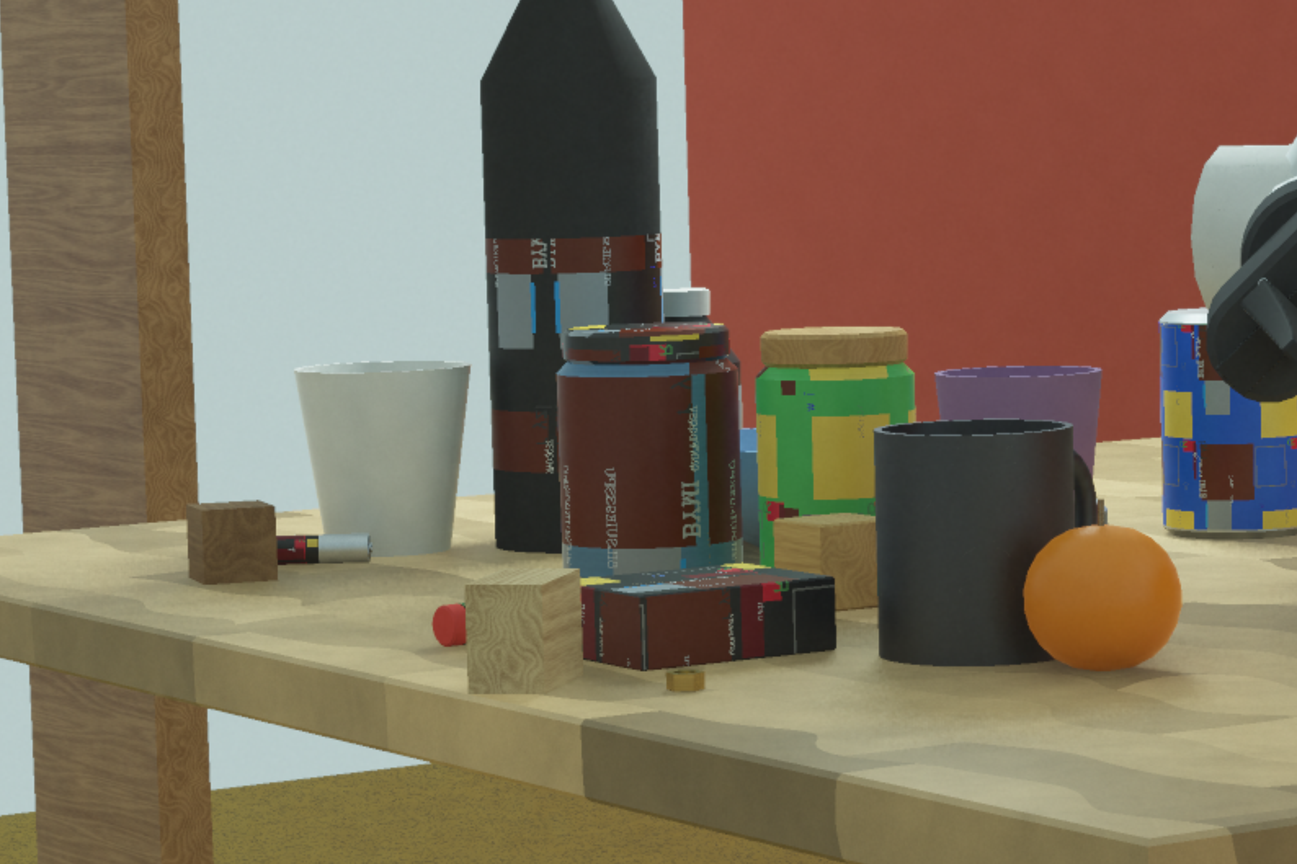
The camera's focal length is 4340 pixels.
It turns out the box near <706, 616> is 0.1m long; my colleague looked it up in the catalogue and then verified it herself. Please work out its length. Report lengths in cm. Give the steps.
True size = 10.0 cm (given)
So the length is 10.0 cm.
